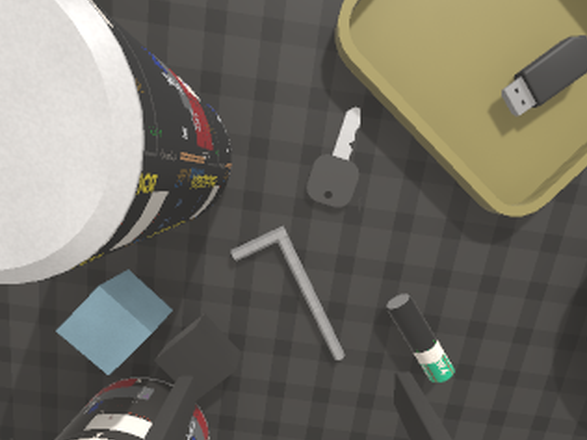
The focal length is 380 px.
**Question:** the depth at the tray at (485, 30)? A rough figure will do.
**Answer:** 19 cm

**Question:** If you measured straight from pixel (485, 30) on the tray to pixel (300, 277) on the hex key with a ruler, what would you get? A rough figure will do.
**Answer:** 14 cm

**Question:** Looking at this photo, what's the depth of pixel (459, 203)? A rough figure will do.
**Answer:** 20 cm

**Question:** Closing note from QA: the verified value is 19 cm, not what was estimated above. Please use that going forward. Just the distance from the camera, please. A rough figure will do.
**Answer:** 19 cm

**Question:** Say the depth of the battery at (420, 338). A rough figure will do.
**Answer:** 18 cm

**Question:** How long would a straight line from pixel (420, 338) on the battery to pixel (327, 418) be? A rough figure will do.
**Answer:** 7 cm

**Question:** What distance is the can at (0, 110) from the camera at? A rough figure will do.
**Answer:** 7 cm

